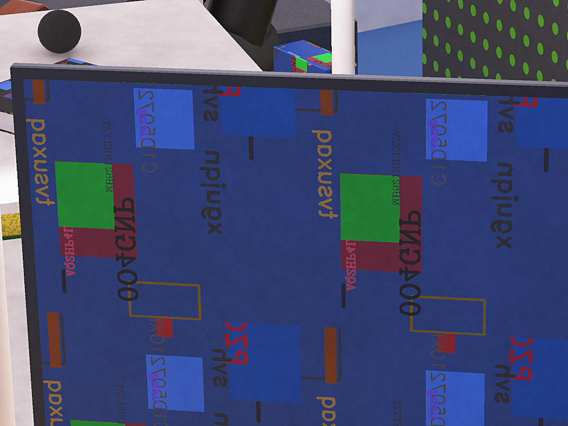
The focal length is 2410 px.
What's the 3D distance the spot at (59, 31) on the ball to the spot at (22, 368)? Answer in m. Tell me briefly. Looks like 0.31m.
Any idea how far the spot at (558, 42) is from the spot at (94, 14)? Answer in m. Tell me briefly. Estimated: 0.57m.
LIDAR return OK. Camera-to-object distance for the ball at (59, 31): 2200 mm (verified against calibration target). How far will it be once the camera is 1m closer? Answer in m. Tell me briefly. That would be 1.2m.
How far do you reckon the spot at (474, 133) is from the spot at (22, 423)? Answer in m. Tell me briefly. 0.6m
